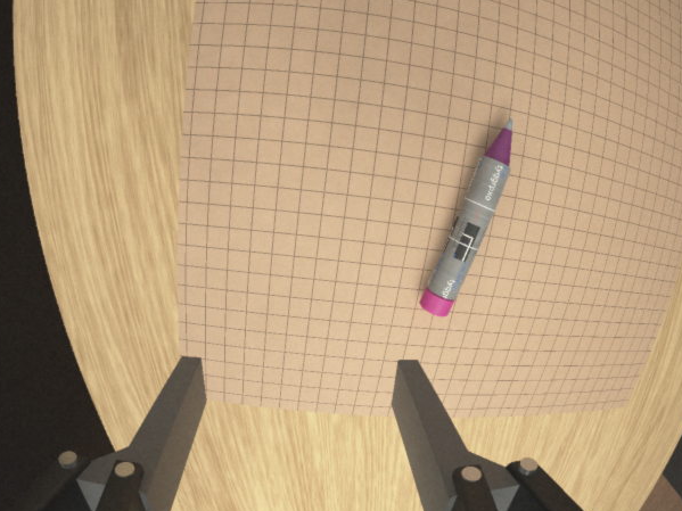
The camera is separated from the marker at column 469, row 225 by 19 cm.
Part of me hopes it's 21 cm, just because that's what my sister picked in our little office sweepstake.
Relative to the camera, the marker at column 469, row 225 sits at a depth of 19 cm.
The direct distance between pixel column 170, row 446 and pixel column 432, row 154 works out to 17.2 cm.
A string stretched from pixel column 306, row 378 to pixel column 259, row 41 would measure 18.6 cm.
